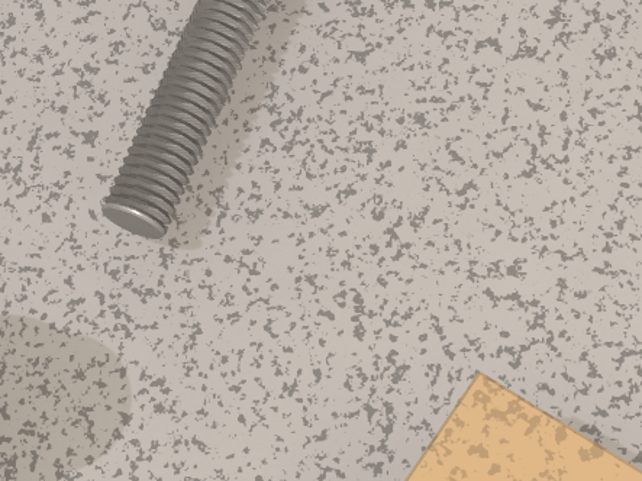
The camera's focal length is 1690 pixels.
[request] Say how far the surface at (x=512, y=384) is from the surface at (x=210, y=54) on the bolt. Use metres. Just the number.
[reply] 0.1
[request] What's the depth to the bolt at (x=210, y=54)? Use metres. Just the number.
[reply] 0.383
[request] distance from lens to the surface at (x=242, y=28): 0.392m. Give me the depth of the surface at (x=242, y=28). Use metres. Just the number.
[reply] 0.392
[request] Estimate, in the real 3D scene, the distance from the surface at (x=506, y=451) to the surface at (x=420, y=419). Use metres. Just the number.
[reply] 0.048
